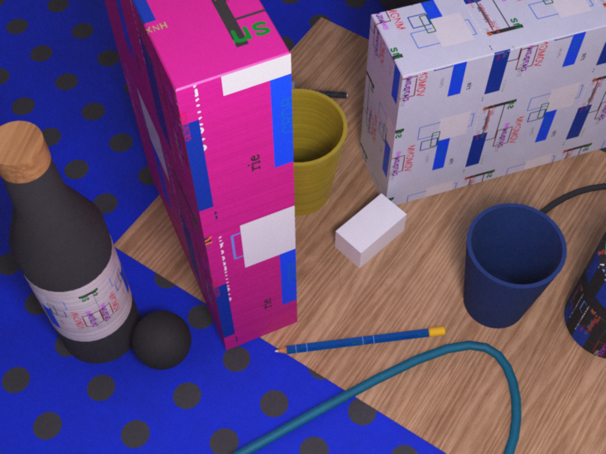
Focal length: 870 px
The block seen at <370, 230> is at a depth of 0.68 m.
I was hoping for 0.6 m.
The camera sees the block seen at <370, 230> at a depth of 0.68 m.
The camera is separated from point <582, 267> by 0.69 m.
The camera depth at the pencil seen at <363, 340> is 0.65 m.
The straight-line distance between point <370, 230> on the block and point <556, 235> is 0.14 m.
